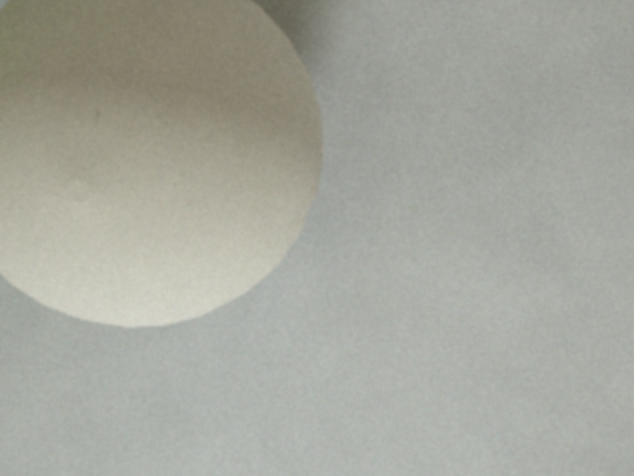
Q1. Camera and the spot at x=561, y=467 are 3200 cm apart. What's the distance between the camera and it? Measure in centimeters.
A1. I think there's been a mix-up: it looks like 22.3 cm, not 3200 cm.

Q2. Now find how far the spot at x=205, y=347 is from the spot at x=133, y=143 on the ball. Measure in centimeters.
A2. 9 cm

